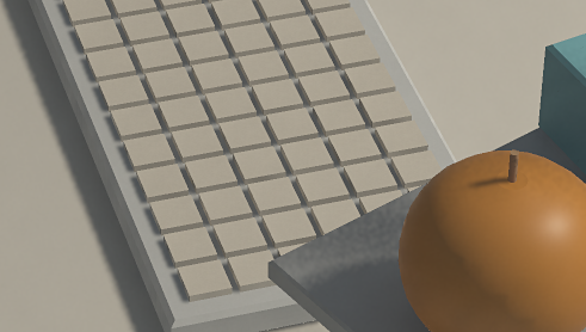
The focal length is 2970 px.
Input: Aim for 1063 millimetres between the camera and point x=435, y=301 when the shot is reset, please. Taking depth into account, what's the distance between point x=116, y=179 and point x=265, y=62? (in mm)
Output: Around 89 millimeters, point to point.
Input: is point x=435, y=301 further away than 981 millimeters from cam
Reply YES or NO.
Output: NO
